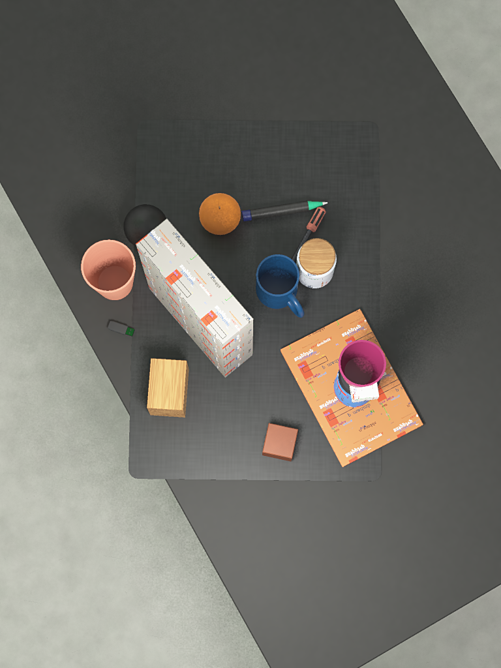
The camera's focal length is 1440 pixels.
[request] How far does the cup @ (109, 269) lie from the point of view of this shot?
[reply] ~2.38 metres
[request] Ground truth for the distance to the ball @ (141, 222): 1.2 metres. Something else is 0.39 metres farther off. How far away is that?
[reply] 1.59 metres
